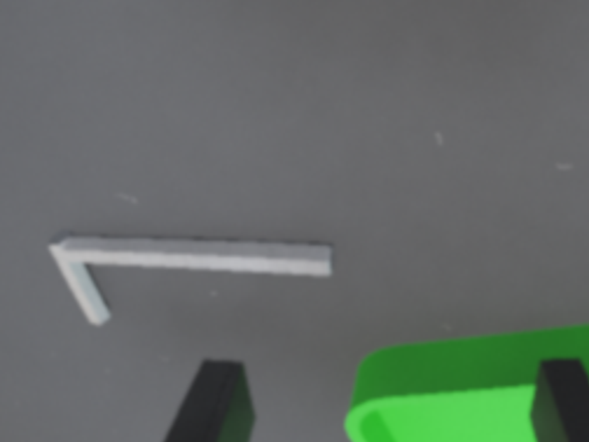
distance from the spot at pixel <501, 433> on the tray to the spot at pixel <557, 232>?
7.8 centimeters.

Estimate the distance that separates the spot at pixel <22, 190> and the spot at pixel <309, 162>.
8.5 centimeters.

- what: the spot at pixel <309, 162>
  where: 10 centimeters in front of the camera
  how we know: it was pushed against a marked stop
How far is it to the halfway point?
5 centimeters.

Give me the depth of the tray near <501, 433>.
13.3 centimeters.

